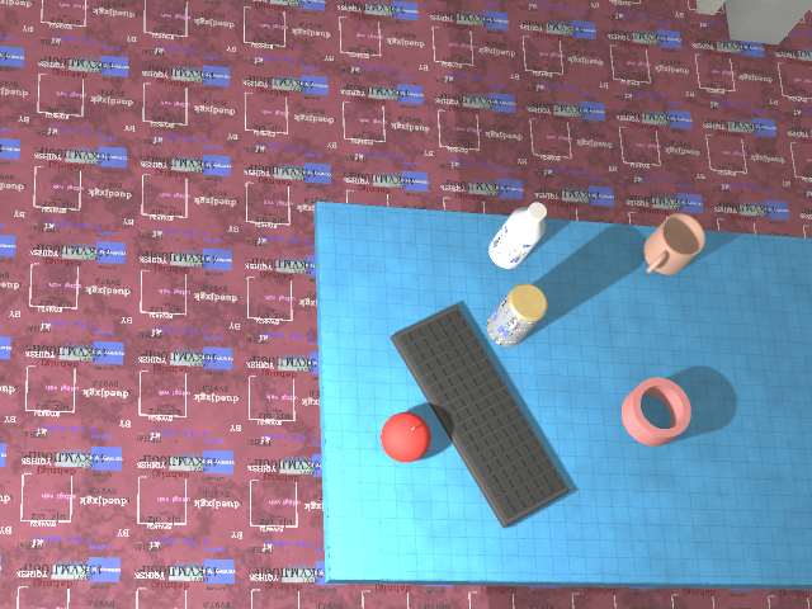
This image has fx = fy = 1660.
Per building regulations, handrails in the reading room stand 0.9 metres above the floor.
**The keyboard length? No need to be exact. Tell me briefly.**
Around 0.4 metres long.

